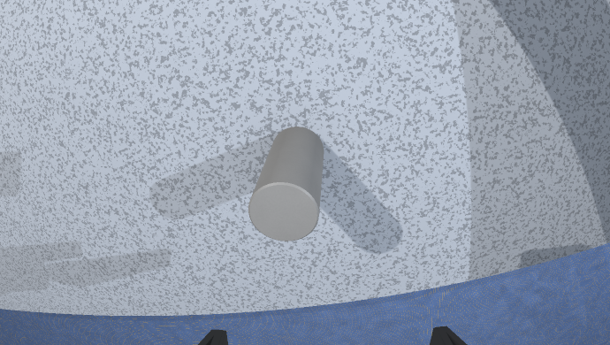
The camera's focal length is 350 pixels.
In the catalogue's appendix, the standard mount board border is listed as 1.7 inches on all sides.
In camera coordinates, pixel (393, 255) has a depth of 10 inches.
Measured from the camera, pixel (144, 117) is 9 inches away.
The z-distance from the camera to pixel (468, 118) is 8 inches.
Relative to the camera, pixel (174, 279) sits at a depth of 12 inches.
